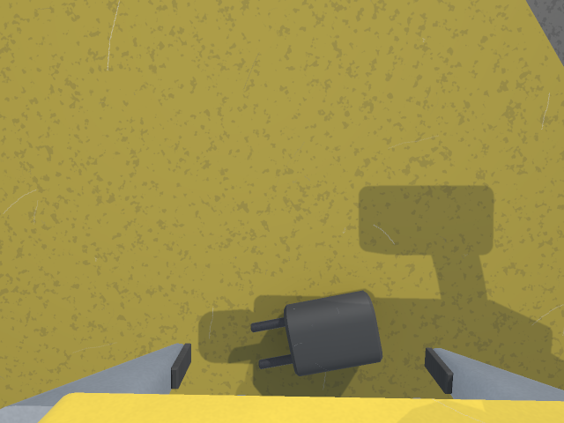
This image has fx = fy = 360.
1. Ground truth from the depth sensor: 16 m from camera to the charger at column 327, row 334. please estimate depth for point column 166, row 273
18.3 cm.
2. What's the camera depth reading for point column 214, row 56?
17.2 cm.
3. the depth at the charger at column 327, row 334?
It looks closer to 16 cm, so I'd double-check that 16 m.
